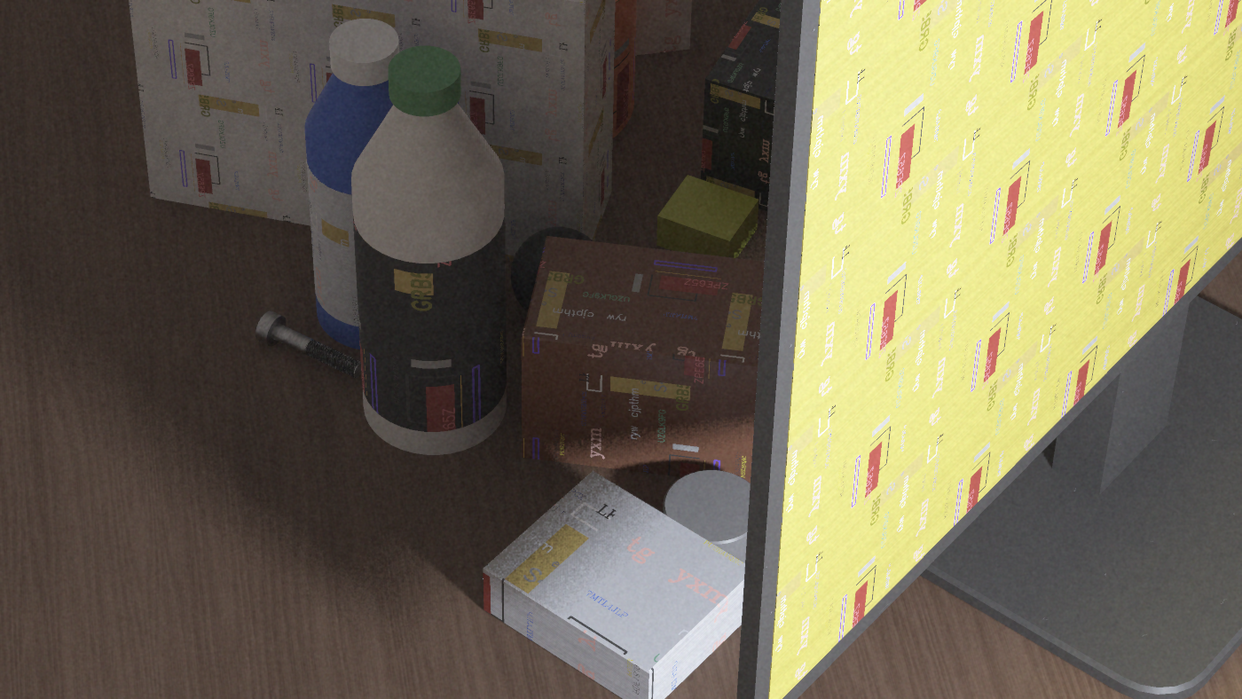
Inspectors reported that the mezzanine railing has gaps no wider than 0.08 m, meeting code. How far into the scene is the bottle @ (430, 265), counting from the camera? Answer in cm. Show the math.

True size ≈ 6.4 cm
Endpoints: (355, 251), (505, 249)
Apparent size = √((505 - 355)² + (251 - 249)²) = 150 px
Focal length ≈ 3390 px
Depth = focal length · true size / apparent size = 3390 · 6.4 / 150 = 144.6 cm
